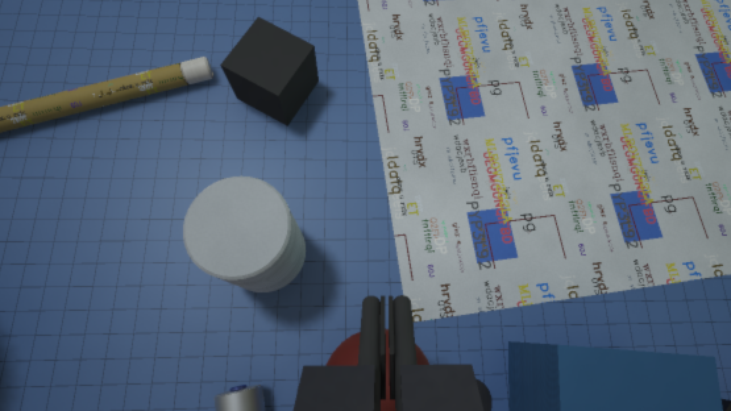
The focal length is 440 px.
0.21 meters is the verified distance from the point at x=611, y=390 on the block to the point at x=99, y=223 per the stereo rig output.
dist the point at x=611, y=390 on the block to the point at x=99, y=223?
0.21 meters
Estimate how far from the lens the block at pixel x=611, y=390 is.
0.14 meters
